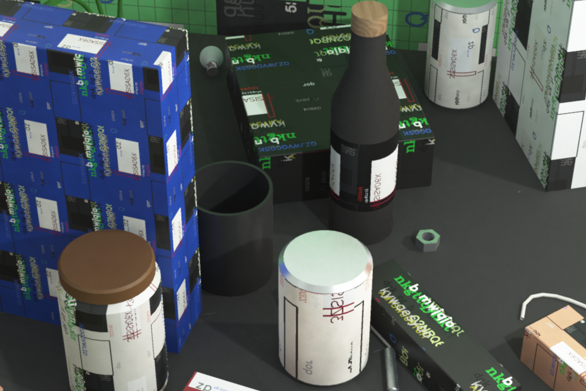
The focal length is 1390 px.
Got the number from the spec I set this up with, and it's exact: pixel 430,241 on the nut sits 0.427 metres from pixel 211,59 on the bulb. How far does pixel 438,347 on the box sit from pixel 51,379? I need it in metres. 0.382 metres
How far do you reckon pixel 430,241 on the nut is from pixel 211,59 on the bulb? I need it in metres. 0.427 metres
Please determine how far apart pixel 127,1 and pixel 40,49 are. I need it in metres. 0.67 metres
